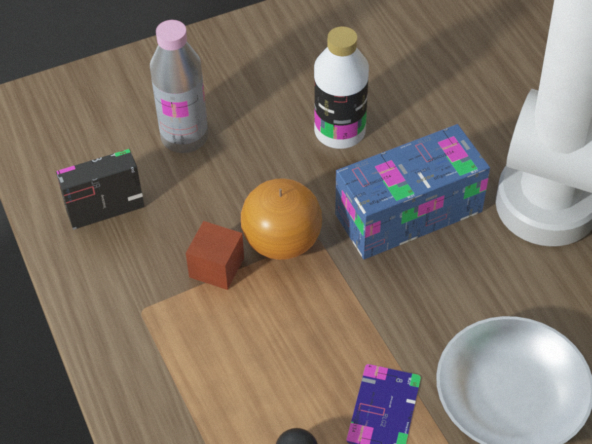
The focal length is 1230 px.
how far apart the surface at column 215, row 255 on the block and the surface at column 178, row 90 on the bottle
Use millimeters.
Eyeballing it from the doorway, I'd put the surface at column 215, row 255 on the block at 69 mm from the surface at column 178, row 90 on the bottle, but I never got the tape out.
around 182 mm
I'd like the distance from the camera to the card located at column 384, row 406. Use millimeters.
around 1156 mm
